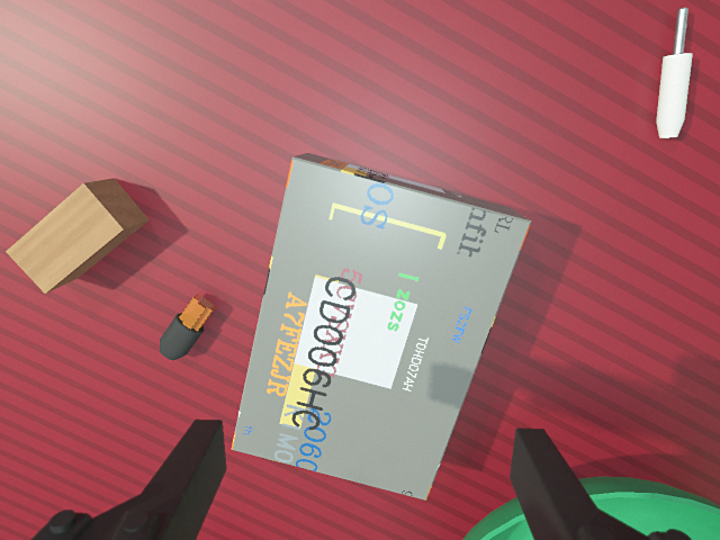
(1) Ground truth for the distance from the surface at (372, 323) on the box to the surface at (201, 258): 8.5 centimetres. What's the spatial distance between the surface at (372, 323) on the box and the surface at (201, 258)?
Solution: 8.5 centimetres.
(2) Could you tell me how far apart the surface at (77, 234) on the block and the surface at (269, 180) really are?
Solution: 7.9 centimetres.
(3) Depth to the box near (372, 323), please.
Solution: 17.4 centimetres.
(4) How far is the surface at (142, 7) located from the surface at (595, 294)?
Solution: 21.7 centimetres.
